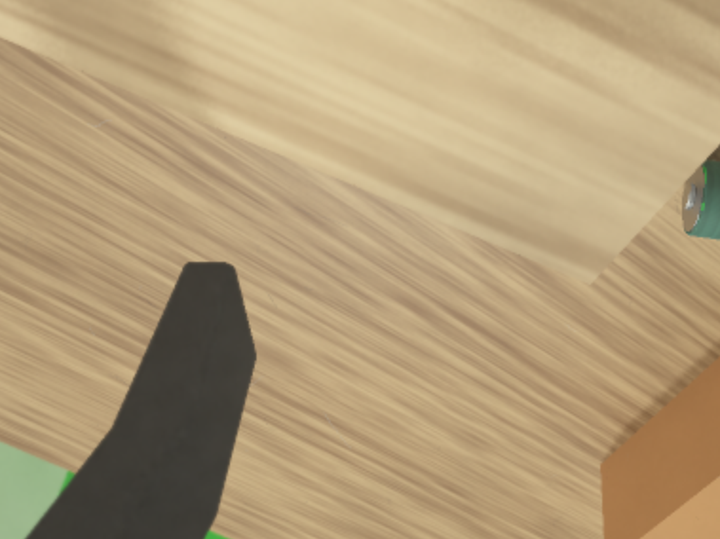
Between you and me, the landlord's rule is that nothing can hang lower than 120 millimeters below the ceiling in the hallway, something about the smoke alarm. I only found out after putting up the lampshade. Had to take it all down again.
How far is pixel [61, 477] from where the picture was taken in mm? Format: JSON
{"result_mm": 1911}
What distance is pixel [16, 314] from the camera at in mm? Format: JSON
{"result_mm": 239}
